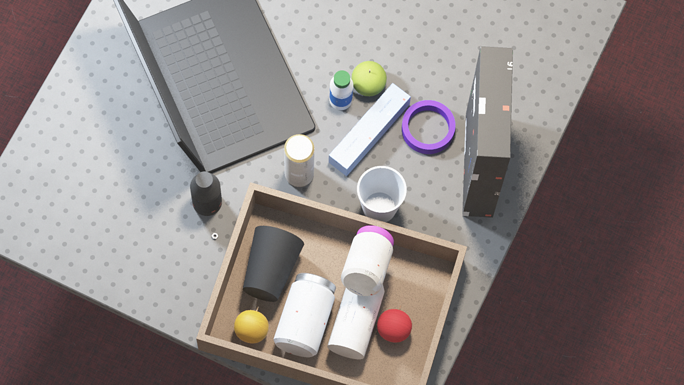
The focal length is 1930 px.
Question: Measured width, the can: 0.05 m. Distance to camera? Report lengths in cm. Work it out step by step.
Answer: Actual size ≈ 5.0 cm (as stated)
Edges: (284, 160), (313, 160)
Size in pixels = 313 - 284 = 29 px
Distance = focal length × actual size / size in pixels = 1930 × 5.0 / 29 = 332.8 cm
